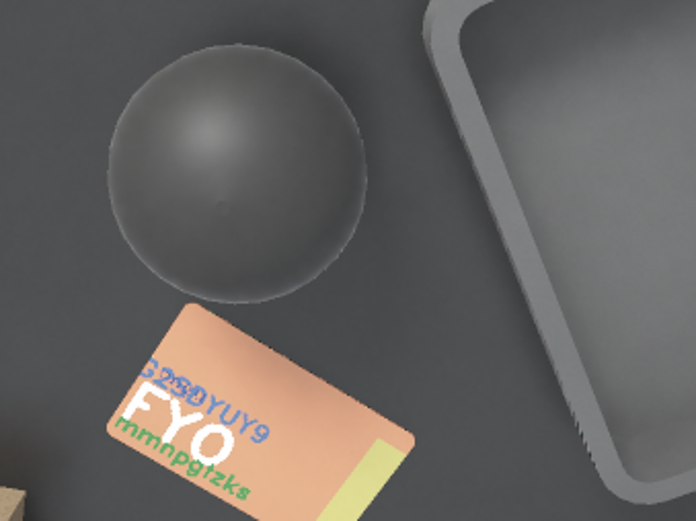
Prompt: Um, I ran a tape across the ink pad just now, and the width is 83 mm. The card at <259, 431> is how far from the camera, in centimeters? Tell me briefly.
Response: Approximately 31 centimetres.

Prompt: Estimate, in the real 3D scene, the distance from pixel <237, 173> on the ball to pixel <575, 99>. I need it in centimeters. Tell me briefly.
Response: ~11 centimetres

